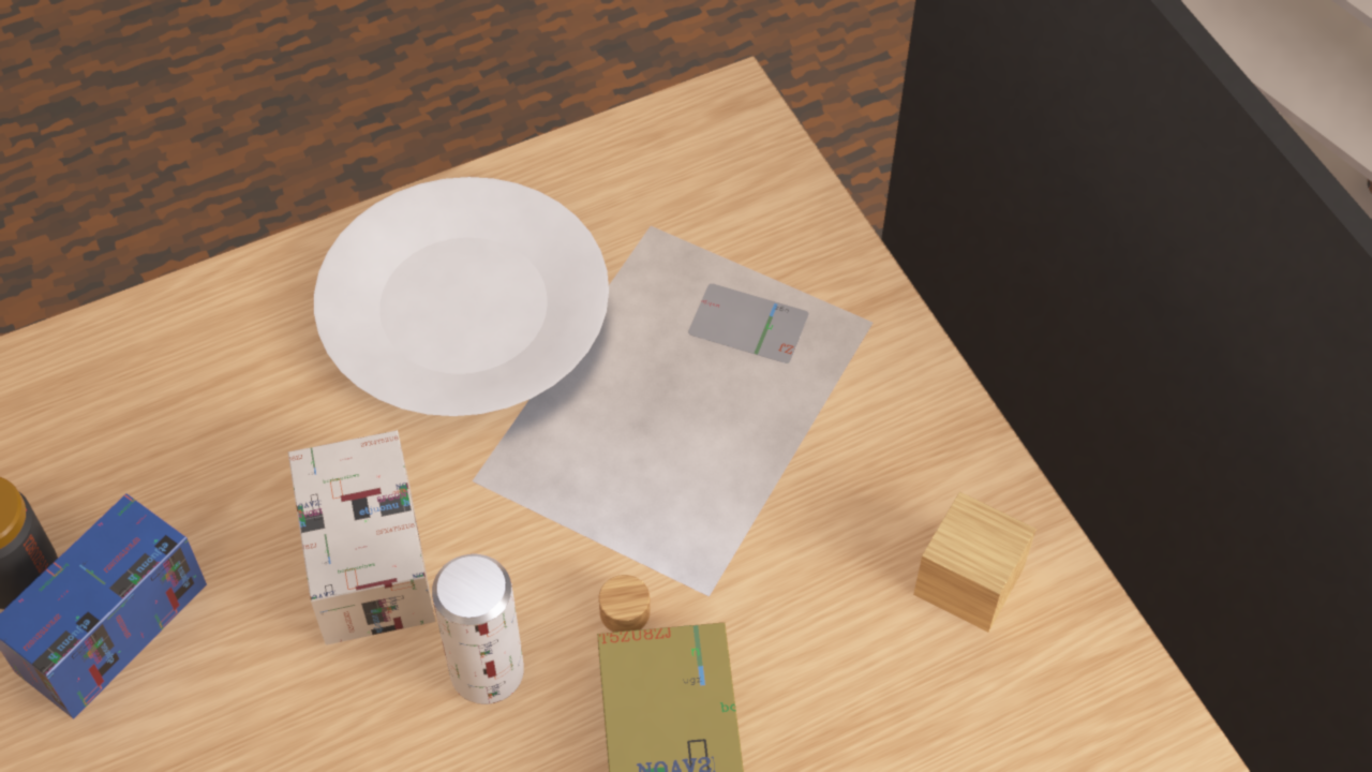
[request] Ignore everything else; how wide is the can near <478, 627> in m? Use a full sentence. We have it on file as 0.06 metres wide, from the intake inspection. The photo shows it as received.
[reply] The can near <478, 627> has a width of 0.06 metres.
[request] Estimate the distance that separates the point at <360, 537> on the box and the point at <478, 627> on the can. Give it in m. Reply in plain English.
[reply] Straight-line distance, the point at <360, 537> on the box to the point at <478, 627> on the can: 0.17 metres.
